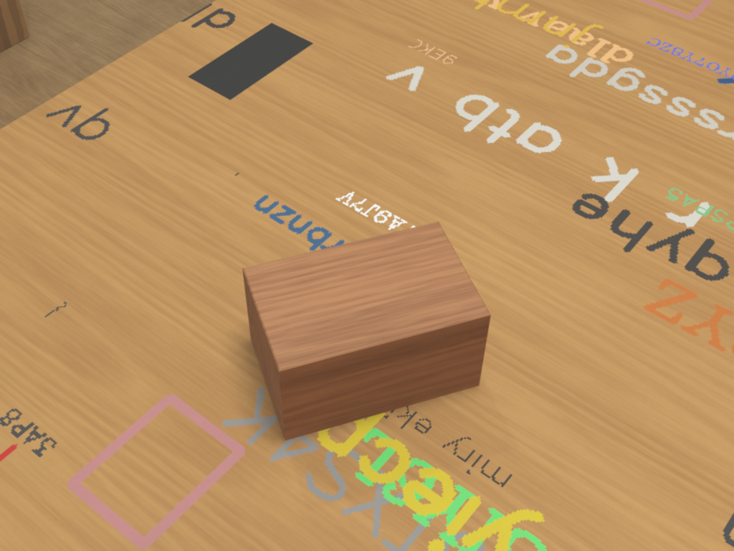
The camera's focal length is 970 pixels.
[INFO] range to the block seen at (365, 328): 8.7 in
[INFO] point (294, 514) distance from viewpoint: 8.7 in
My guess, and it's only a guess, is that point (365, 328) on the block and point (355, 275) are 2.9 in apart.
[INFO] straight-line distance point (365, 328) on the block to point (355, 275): 0.6 in
